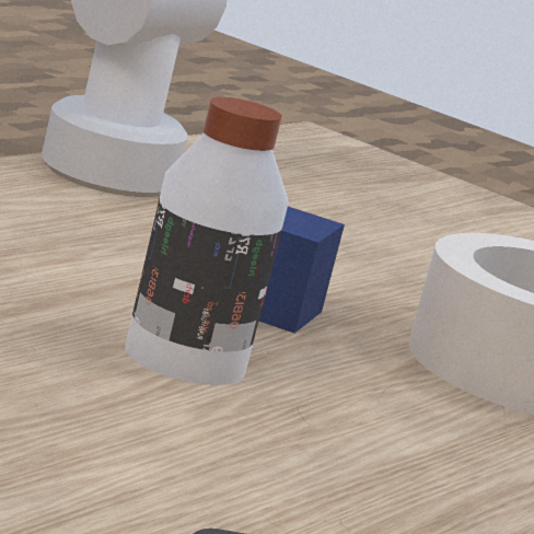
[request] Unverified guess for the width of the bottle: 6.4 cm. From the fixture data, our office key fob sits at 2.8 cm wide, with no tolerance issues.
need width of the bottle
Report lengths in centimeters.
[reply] 5.1
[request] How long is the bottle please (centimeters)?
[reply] 11.7
